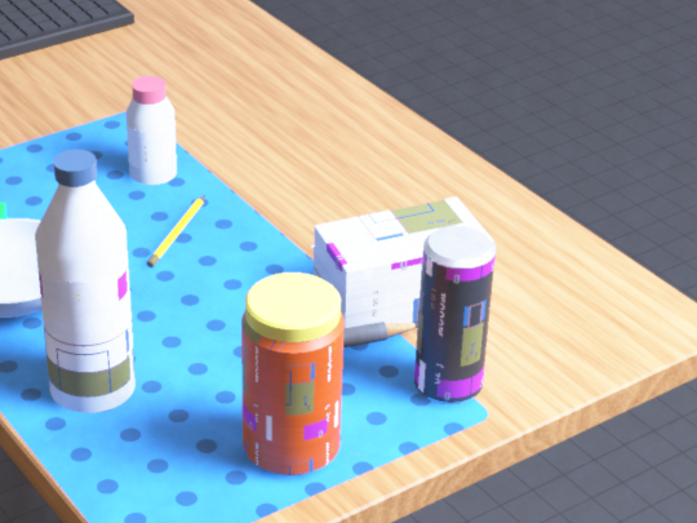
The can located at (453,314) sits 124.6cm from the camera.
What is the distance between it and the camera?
124.6cm
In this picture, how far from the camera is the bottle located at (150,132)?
around 151.8cm
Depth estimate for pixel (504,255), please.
around 147cm
